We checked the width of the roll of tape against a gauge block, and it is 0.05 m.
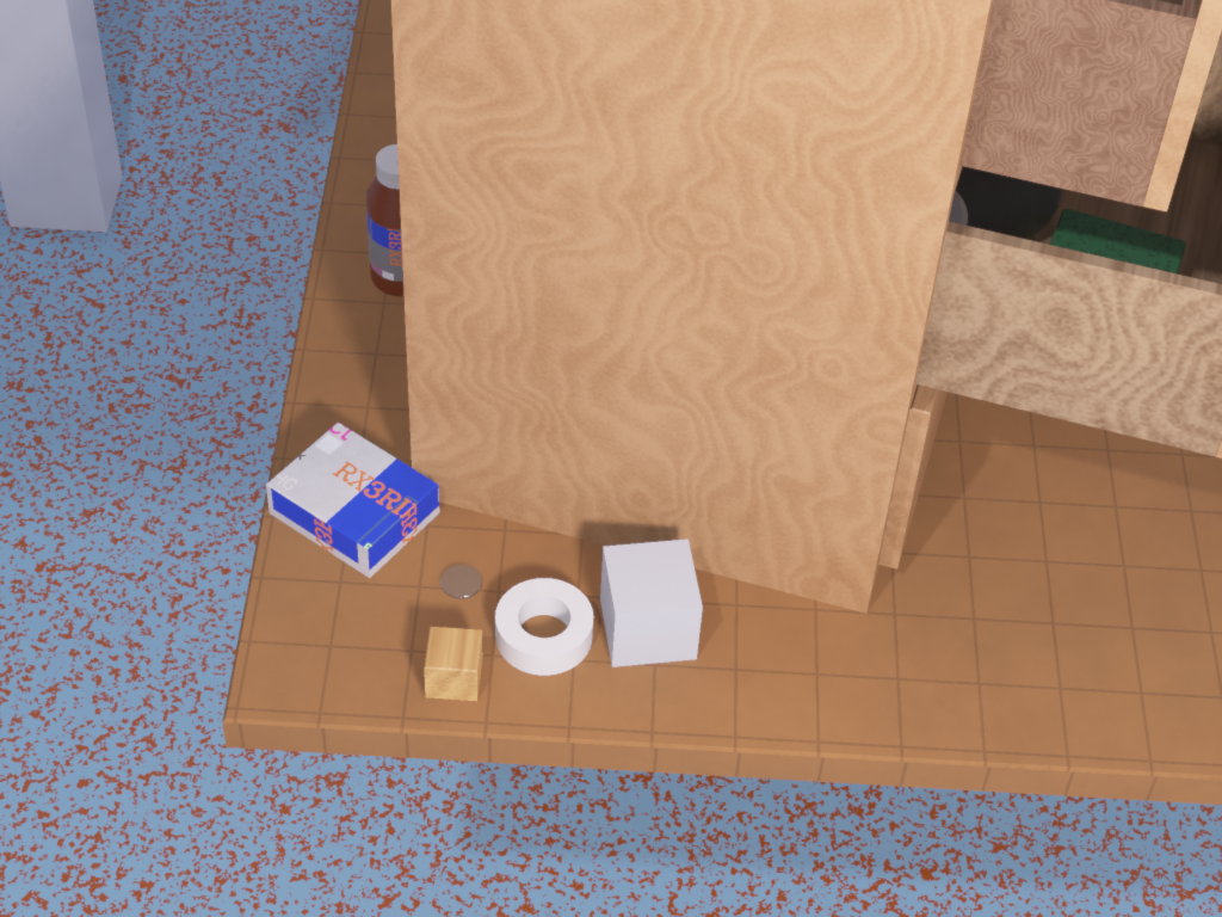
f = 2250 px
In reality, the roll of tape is 0.05 m wide.
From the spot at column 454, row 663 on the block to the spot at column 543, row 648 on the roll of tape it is 0.05 m.
